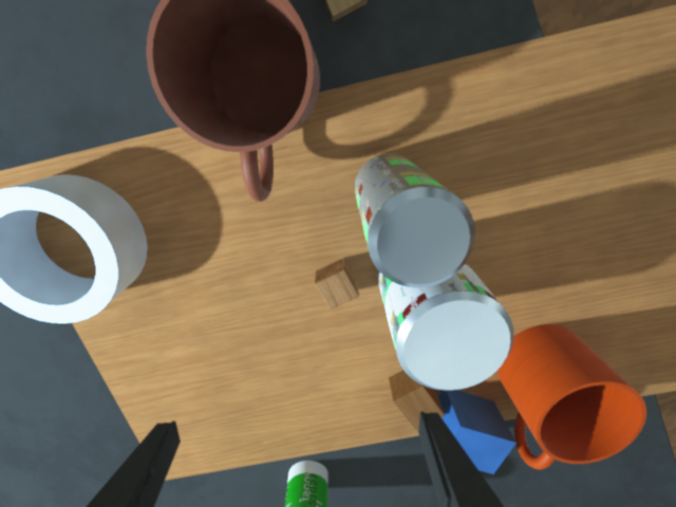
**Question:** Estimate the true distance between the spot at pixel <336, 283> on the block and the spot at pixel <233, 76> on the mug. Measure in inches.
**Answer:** around 6.8 in

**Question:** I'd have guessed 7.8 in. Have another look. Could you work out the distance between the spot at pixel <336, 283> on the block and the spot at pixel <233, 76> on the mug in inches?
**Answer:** around 6.8 in

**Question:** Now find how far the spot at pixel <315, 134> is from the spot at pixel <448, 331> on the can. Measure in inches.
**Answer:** around 6.9 in

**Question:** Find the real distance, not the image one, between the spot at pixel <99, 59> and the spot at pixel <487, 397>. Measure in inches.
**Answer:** around 17.7 in

